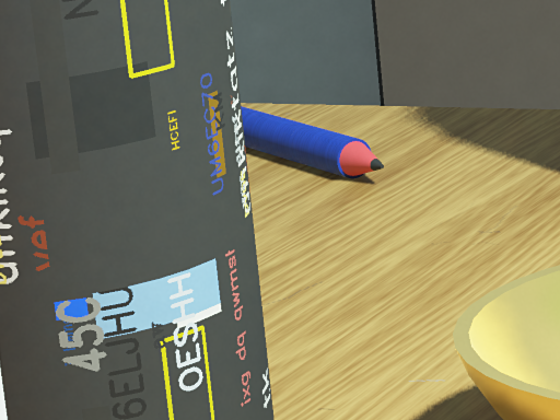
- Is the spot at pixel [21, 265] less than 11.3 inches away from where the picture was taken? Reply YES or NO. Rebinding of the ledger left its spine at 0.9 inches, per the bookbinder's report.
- NO
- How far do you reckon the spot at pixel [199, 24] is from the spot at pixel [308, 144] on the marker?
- 10.6 inches
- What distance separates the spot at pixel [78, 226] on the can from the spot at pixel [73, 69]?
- 1.1 inches
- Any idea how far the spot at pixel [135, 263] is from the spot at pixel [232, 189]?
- 1.1 inches
